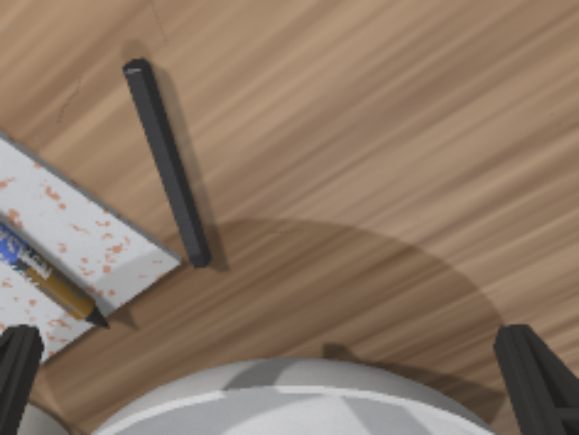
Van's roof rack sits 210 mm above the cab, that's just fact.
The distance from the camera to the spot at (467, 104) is 144 mm.
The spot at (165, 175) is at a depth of 150 mm.
